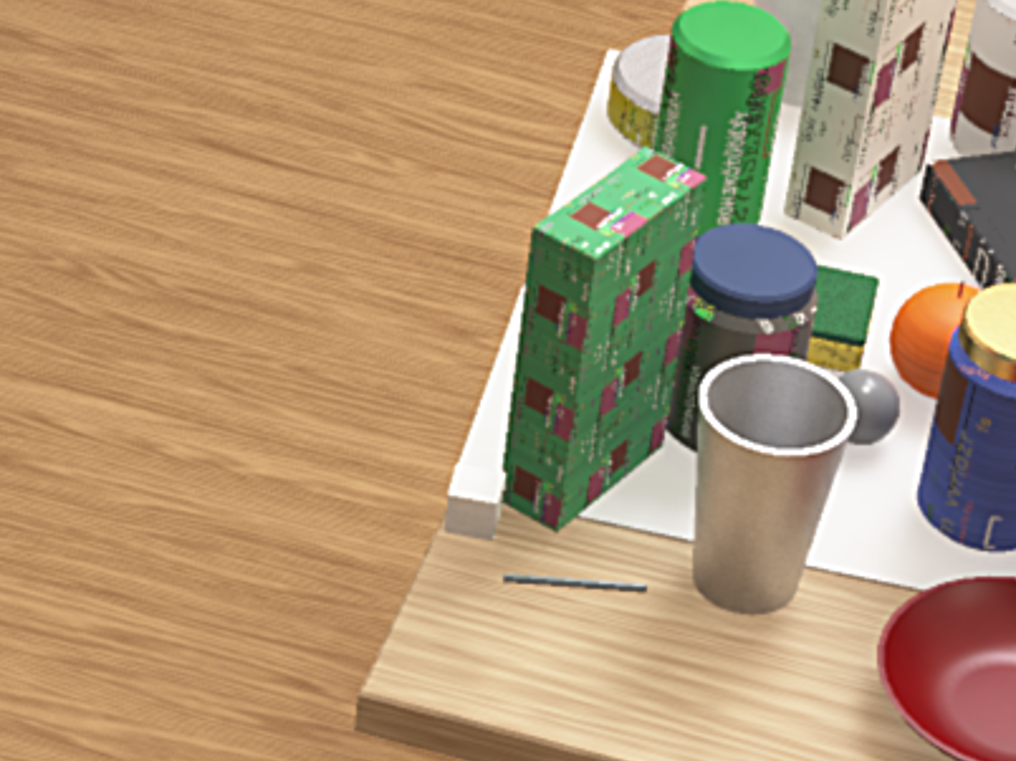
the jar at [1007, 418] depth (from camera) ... 1.8 metres.
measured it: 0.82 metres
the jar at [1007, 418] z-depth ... 0.82 metres.
